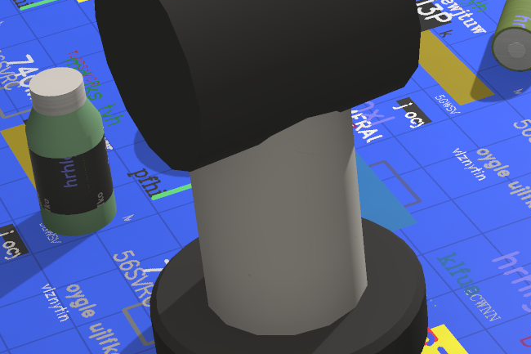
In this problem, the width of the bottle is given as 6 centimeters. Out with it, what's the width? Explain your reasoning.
Actual span = 6.0 cm (your figure)
No estimate is needed, so the answer is 6.0 cm.
